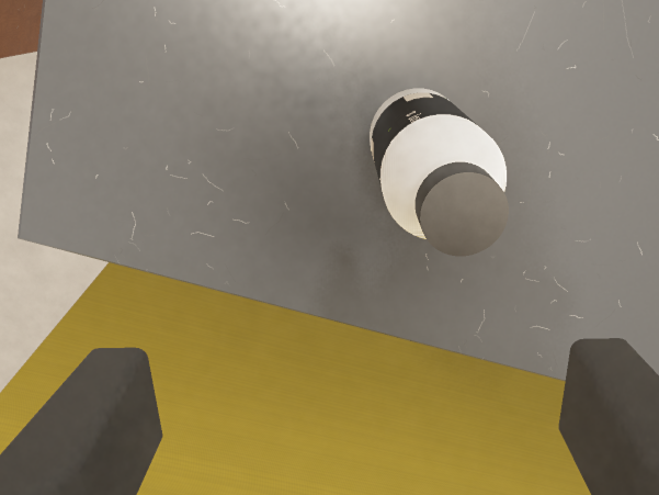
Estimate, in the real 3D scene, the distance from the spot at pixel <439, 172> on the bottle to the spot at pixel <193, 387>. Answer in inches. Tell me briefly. About 12.8 inches, straight-line.
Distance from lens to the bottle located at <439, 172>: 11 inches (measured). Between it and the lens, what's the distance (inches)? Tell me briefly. From what you told me, 11 inches.
